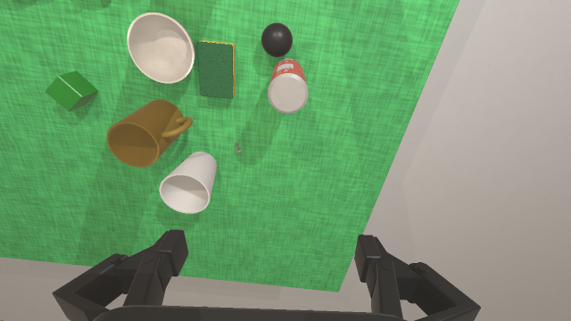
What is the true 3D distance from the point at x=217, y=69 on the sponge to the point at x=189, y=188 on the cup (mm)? 240 mm
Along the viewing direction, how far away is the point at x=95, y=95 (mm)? 468 mm
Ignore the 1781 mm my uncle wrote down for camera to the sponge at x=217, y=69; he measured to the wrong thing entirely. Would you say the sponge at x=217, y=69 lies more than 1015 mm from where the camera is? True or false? False
